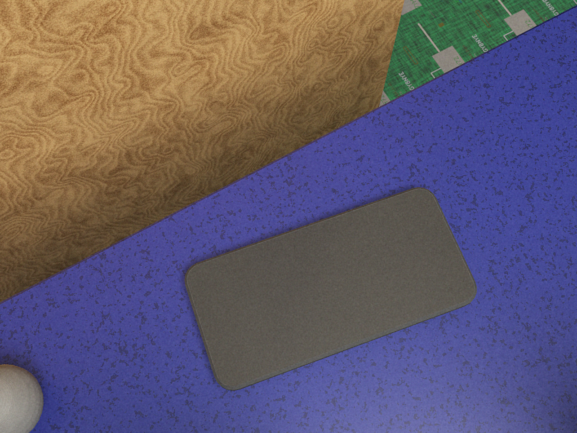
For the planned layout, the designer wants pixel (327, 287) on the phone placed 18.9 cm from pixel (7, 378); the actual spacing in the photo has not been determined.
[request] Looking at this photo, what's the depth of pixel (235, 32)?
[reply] Roughly 61.2 cm from the viewpoint.
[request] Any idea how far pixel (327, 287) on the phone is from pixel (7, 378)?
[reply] Just about 17.1 cm.
